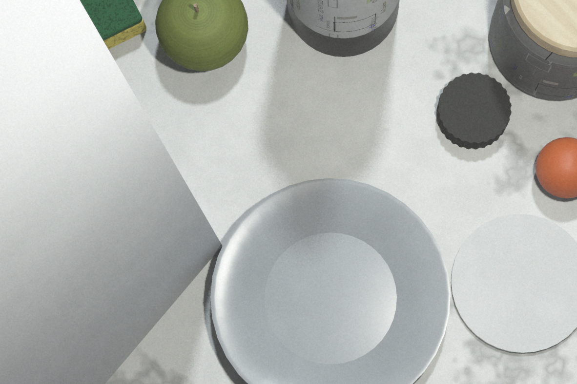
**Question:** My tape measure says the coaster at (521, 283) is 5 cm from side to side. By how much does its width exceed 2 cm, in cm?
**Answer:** 3 cm

